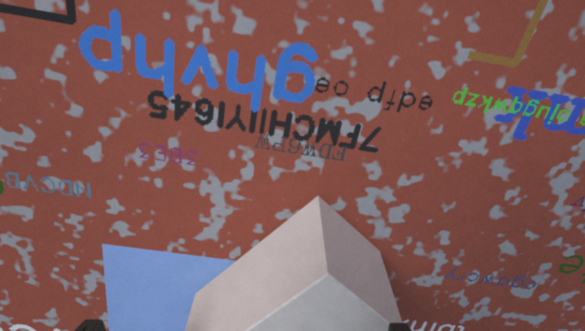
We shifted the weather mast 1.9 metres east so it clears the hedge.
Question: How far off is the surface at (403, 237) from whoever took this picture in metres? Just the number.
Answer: 0.127

